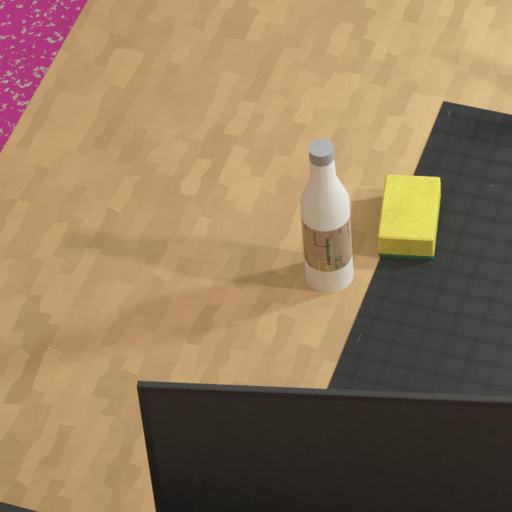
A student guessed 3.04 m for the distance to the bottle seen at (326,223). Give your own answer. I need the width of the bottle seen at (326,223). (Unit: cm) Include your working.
Depth ≈ 341.2 cm
Opposite edges: (300, 217), (349, 213)
Span in pixels = sqrt((349 - 300)^2 + (217 - 213)^2) = 49 px
Focal length ≈ 2830 px
Actual span = depth * span in pixels / focal length = 341.2 * 49 / 2830 = 5.9 cm
